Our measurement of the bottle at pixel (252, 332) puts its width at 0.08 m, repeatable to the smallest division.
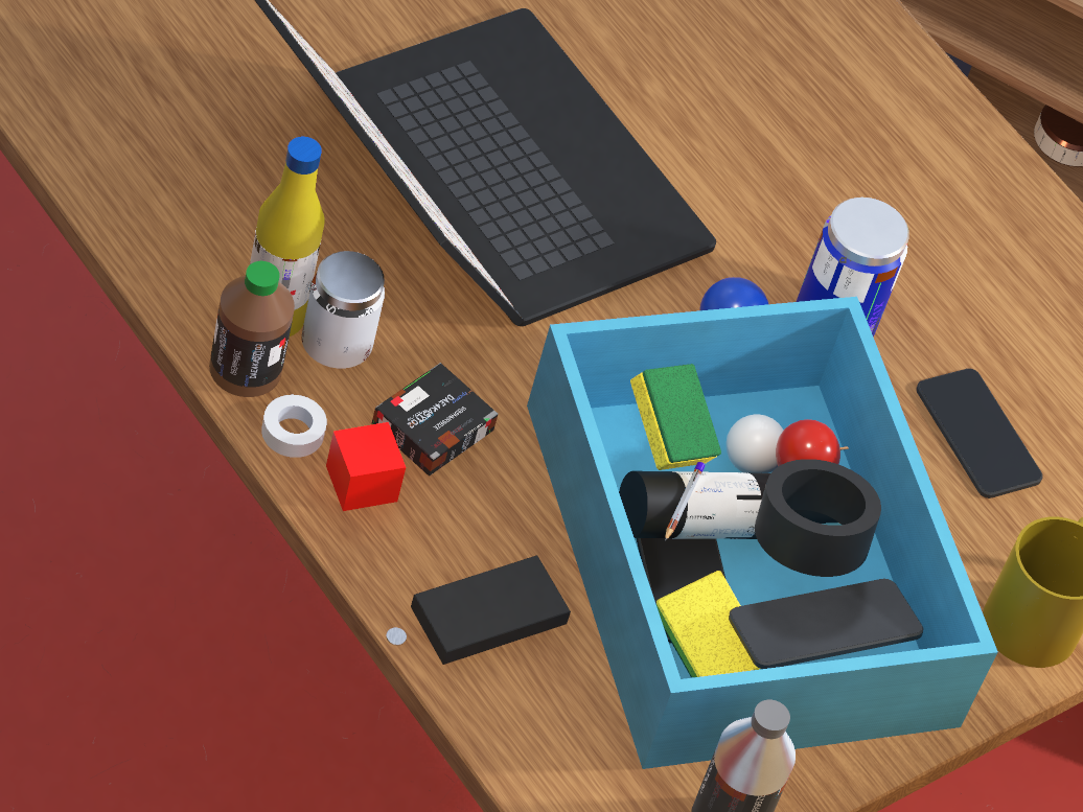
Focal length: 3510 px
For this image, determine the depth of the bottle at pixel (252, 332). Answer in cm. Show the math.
Actual size ≈ 8.0 cm (given)
Endpoints: (217, 322), (289, 335)
Size in the image = √((289 - 217)² + (335 - 322)²) = 73 px
Distance from the camera = focal length × actual size / size in the image = 3510 × 8.0 / 73 = 384.7 cm
